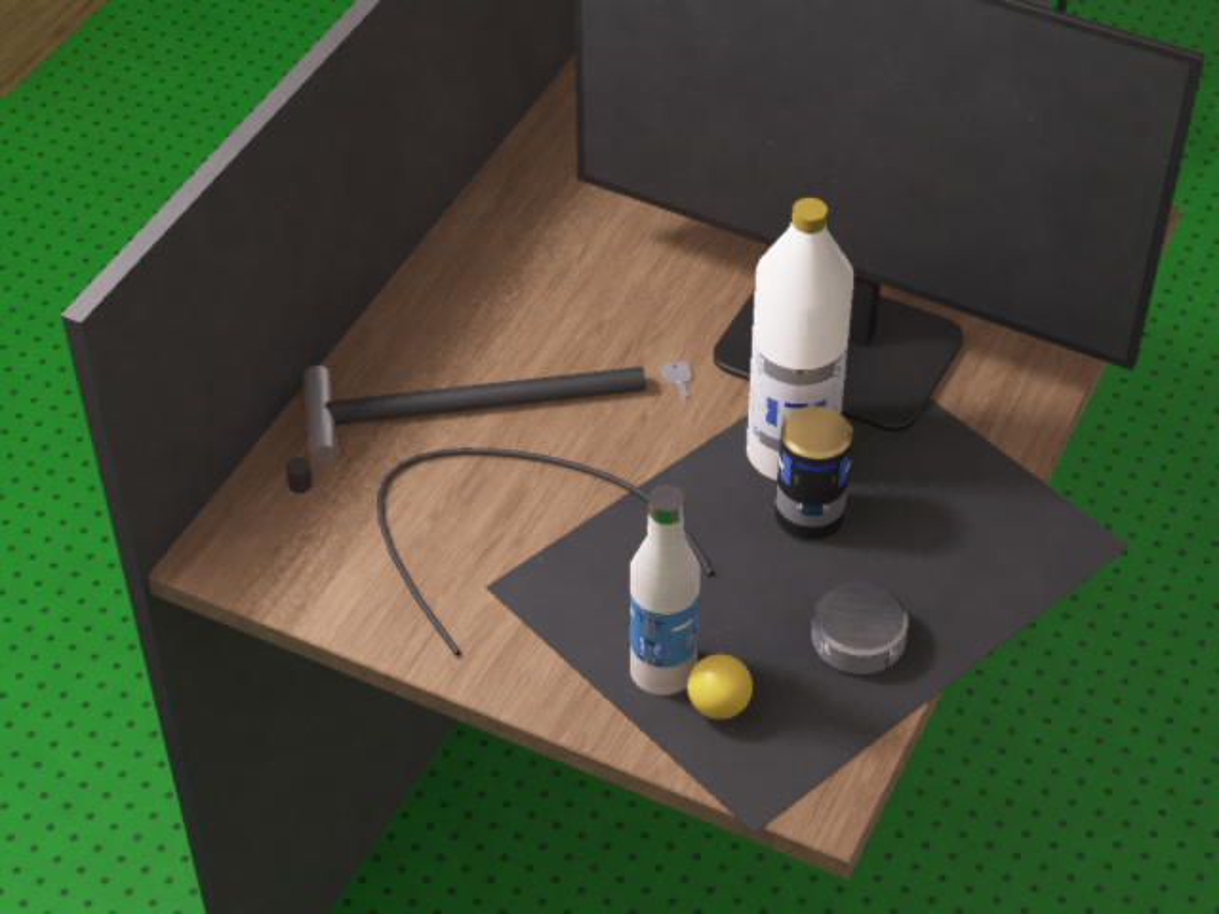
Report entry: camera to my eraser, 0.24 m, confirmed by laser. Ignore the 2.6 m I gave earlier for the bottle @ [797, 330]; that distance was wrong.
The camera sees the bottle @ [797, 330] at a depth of 2.15 m.
